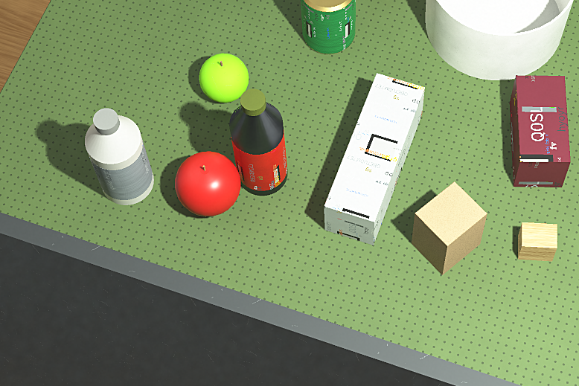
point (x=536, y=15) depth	1.76 m
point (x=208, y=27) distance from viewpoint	1.77 m
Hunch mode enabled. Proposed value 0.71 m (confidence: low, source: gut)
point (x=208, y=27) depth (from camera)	1.77 m
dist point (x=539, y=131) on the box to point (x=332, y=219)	0.29 m
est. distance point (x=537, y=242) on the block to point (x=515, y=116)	0.18 m
